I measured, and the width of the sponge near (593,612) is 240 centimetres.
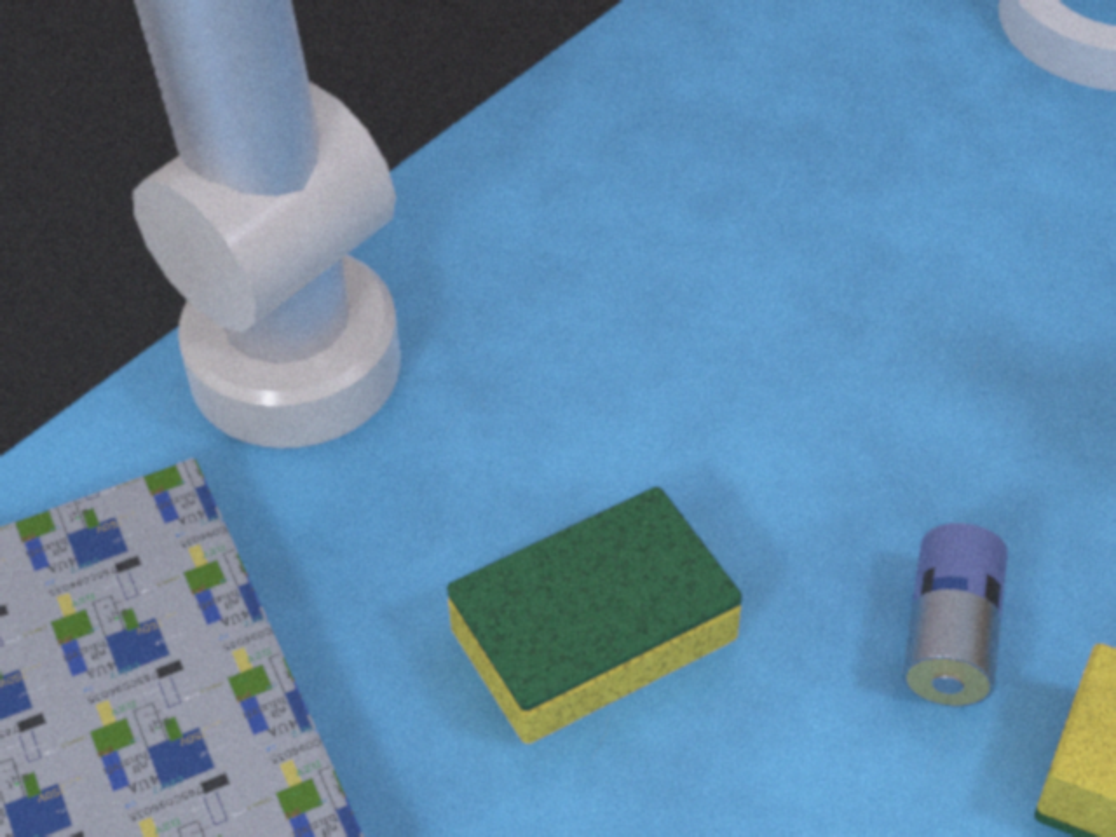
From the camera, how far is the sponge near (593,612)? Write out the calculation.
240 centimetres can't be right, so I'll go by the picture.
True span ≈ 6.6 cm
Opposite edges: (557, 532), (636, 689)
Span in pixels = sqrt((636 - 557)^2 + (689 - 532)^2) = 176 px
Focal length ≈ 1900 px
Depth = focal length * true span / span in pixels = 1900 * 6.6 / 176 = 71.2 cm
